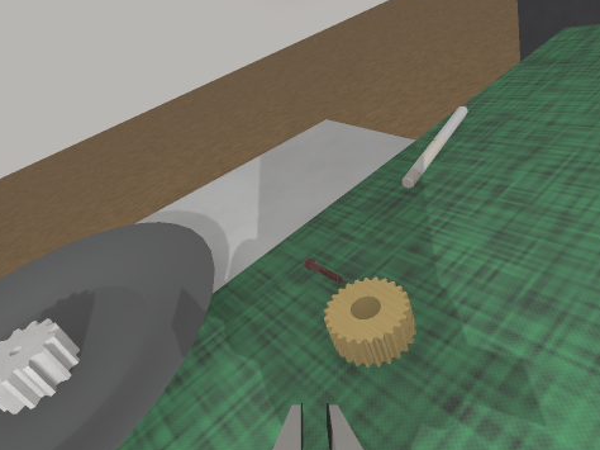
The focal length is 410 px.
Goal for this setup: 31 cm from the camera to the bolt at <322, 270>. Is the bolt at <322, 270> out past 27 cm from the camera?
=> no
